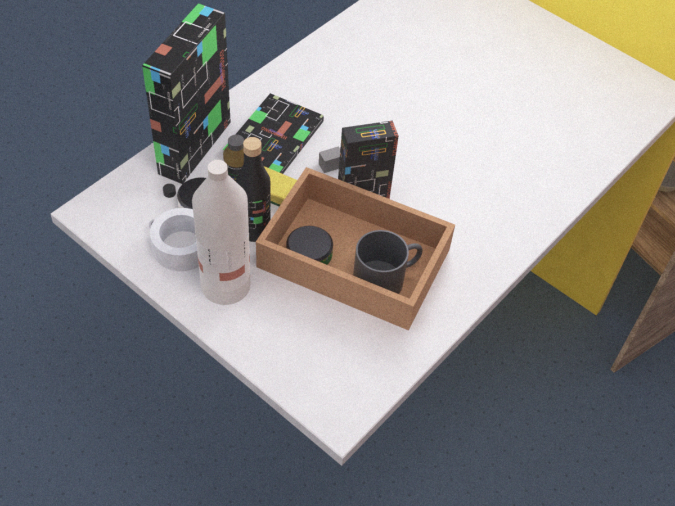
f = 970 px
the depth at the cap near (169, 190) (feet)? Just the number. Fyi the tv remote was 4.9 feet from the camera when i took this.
6

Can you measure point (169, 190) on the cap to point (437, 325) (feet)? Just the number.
1.9

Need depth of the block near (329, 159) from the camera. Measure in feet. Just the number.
6.2

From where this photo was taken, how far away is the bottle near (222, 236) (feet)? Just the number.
5.1

